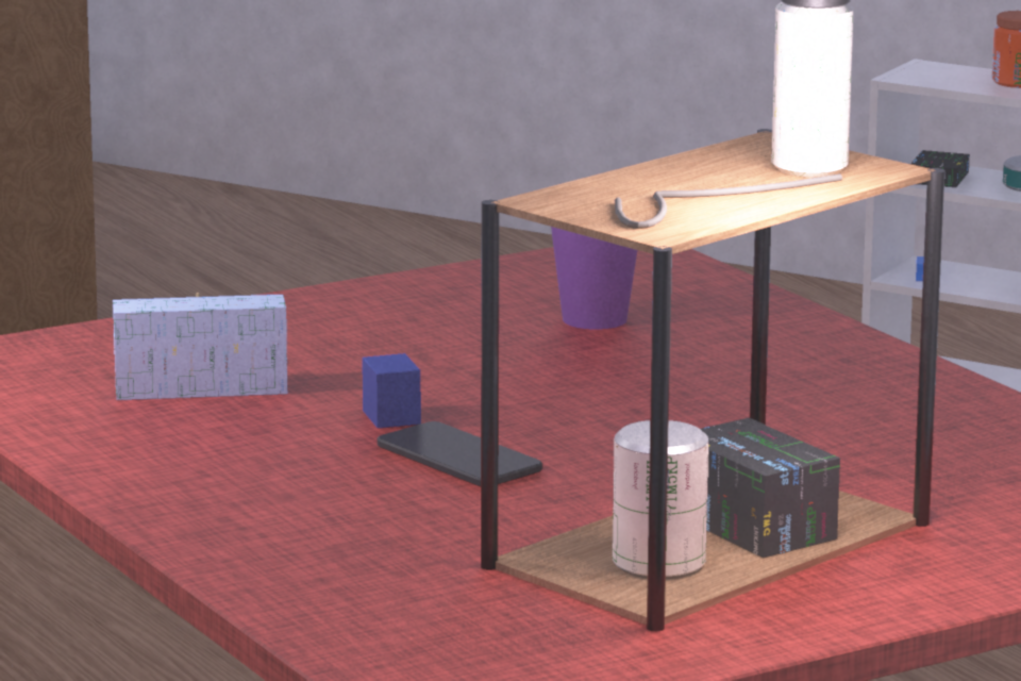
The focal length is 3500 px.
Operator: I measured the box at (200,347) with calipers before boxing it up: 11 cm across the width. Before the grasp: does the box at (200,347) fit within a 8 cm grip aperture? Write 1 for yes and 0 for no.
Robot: 0
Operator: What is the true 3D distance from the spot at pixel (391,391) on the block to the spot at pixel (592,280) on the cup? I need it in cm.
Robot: 42 cm
